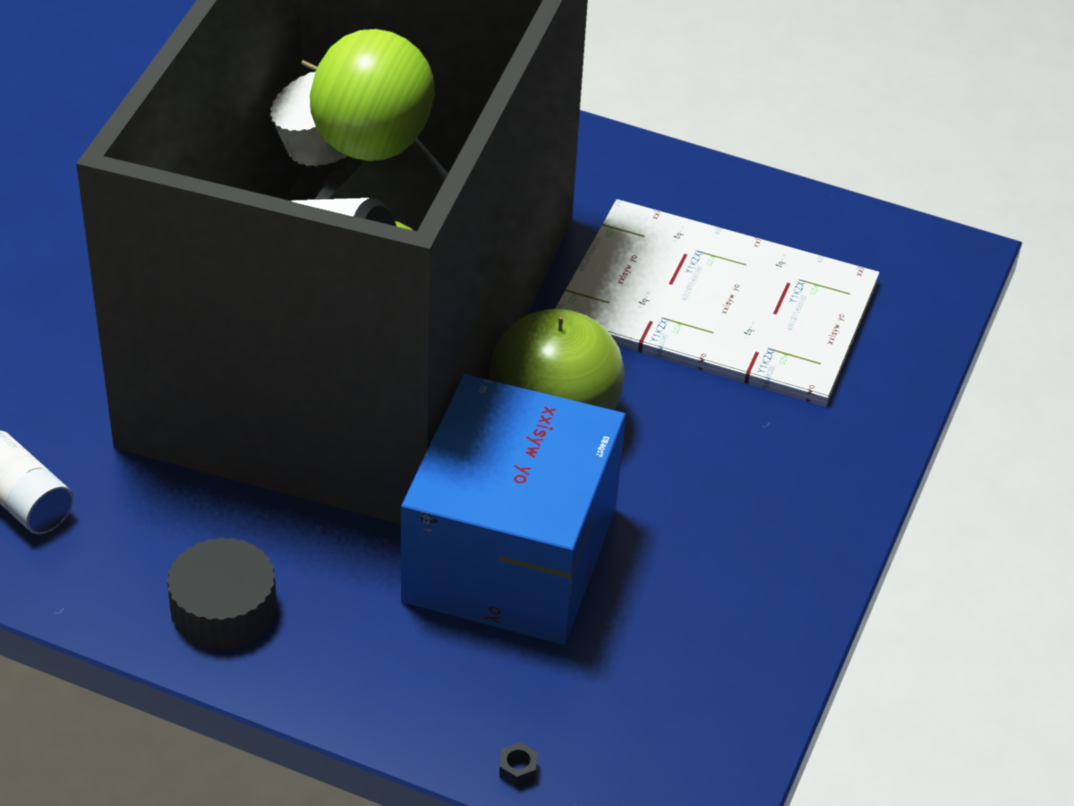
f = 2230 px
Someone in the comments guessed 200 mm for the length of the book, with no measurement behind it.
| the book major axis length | 185 mm |
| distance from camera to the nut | 1192 mm |
